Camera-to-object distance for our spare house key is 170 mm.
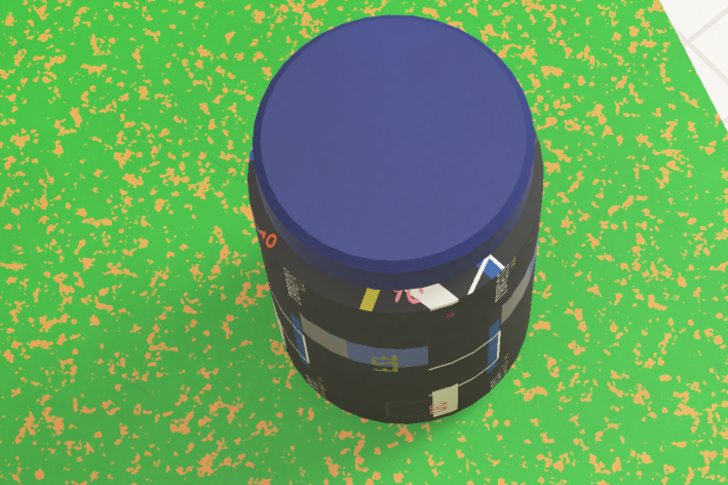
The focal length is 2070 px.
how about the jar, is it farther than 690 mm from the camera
Nope

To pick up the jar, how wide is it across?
65 mm

